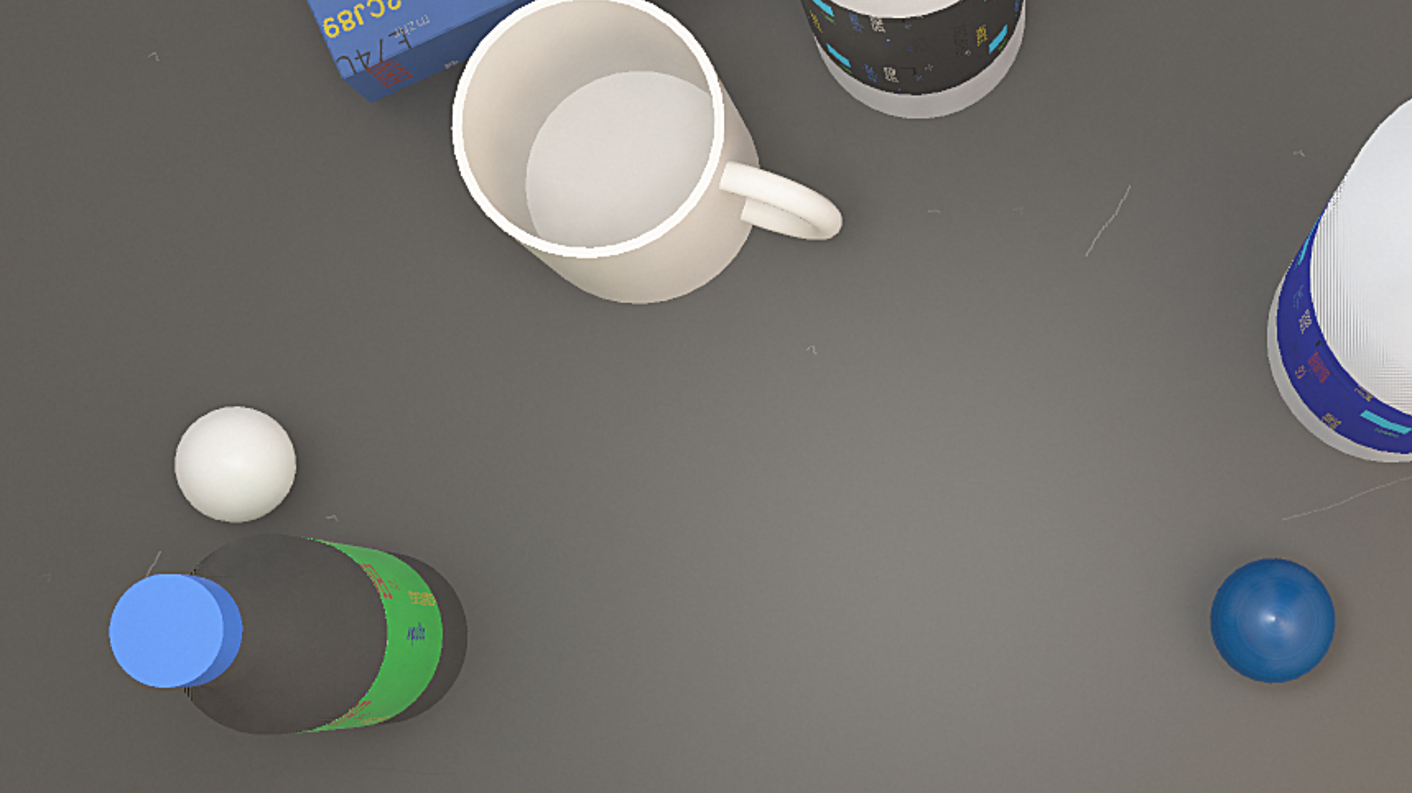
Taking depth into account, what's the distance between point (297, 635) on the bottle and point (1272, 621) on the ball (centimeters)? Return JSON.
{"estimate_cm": 31.7}
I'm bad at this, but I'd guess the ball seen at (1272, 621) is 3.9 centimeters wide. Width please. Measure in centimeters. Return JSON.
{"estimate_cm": 4.2}
